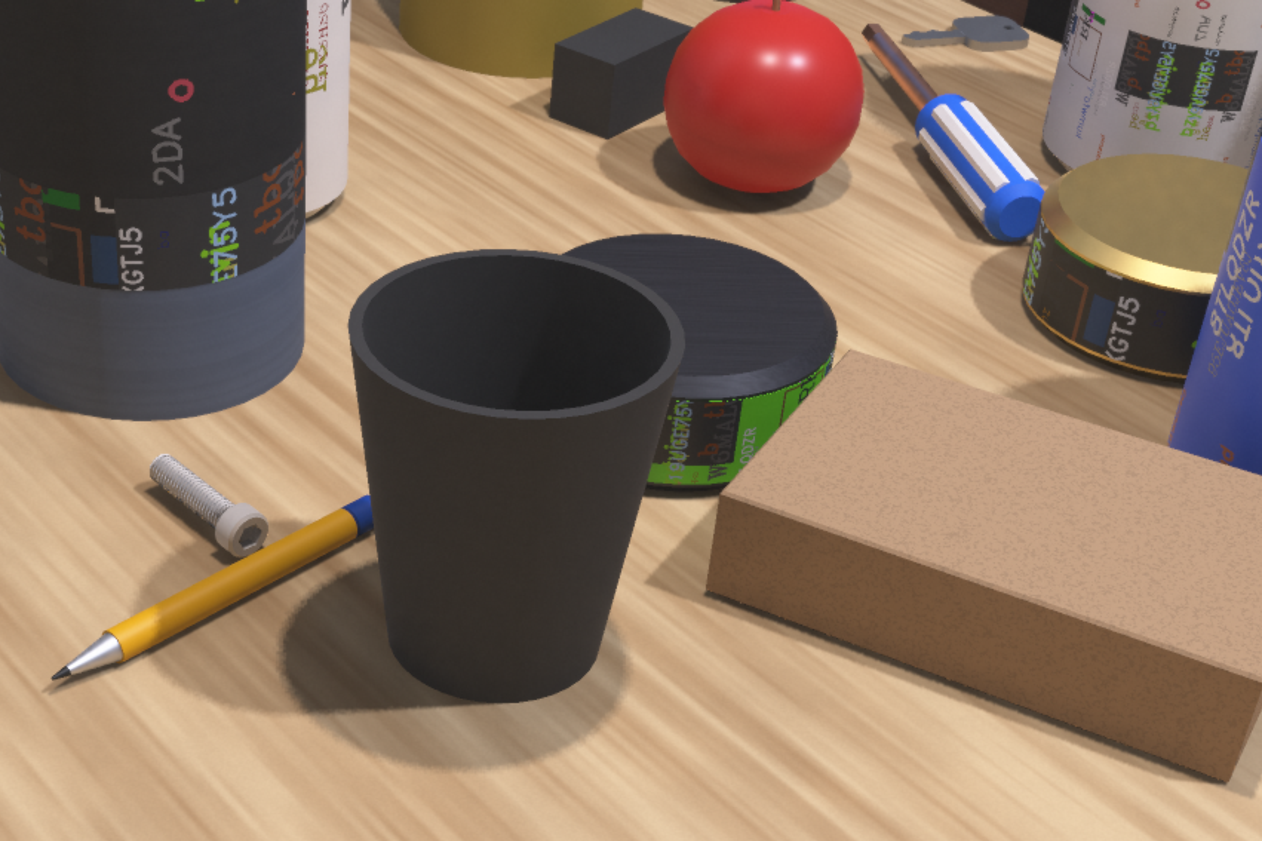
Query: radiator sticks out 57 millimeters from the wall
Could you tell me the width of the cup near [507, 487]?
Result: ~61 millimeters
